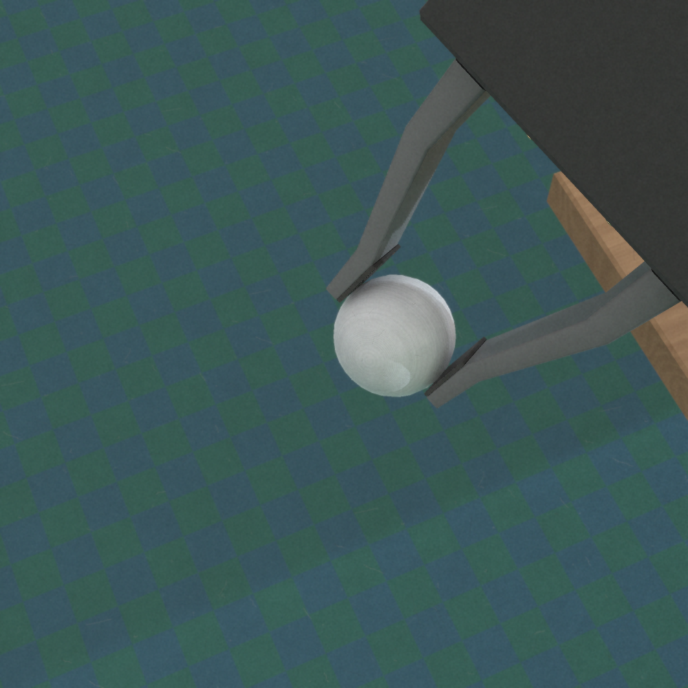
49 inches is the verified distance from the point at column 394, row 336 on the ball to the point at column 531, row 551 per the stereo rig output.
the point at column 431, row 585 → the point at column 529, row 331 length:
48 inches.
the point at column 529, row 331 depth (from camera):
19 inches.
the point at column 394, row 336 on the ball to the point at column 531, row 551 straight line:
49 inches.
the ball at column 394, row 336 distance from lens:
19 inches.
